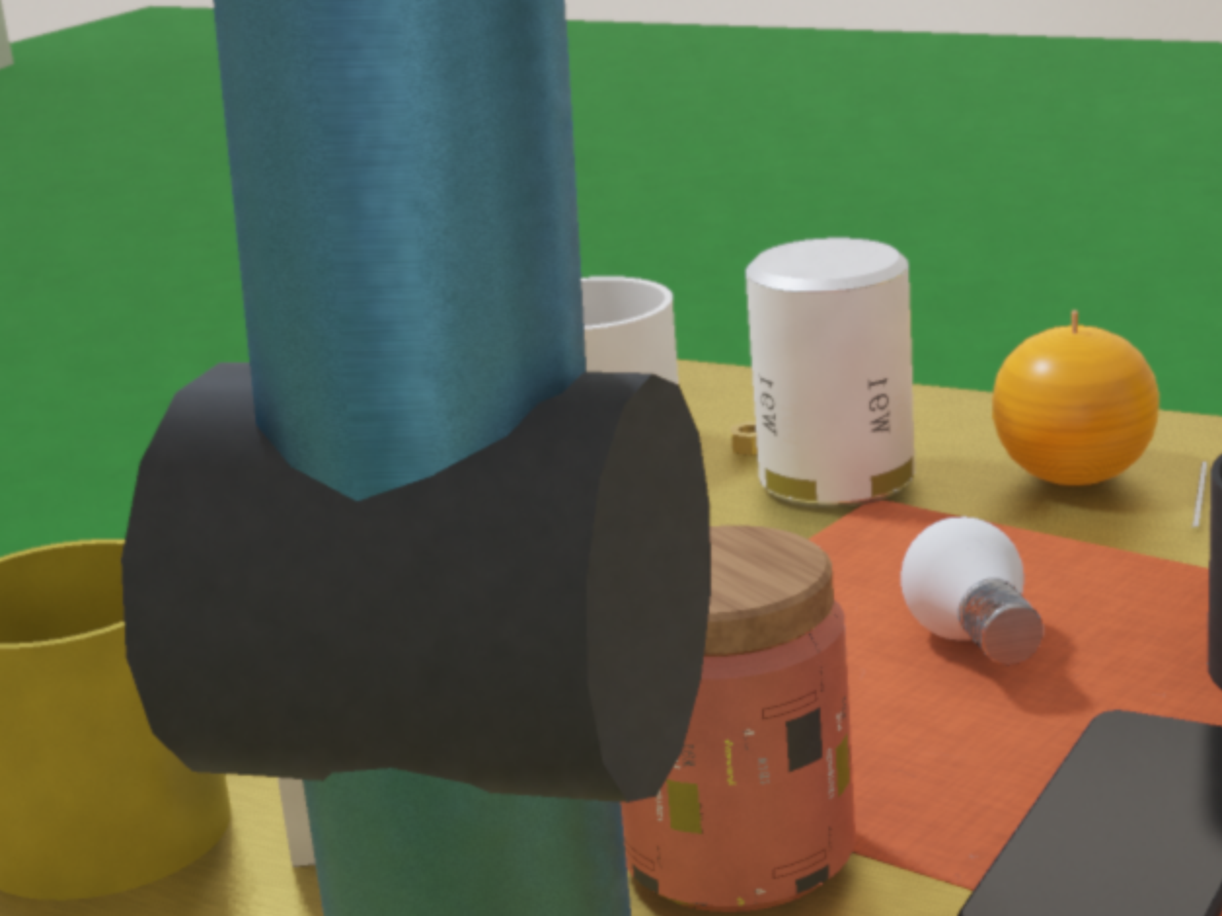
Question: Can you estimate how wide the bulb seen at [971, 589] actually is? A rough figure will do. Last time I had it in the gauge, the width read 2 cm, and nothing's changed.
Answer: 2 cm

